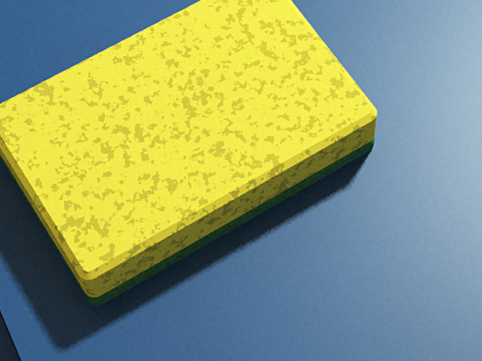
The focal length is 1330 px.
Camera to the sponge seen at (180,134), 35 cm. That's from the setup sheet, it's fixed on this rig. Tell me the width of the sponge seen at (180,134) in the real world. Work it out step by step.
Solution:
Depth ≈ 35.0 cm, as given
Endpoints: (131, 35), (240, 224)
Size in the image = √((240 - 131)² + (224 - 35)²) = 218 px
Physical size = depth × size in the image / focal length = 35.0 × 218 / 1330 = 5.7 cm
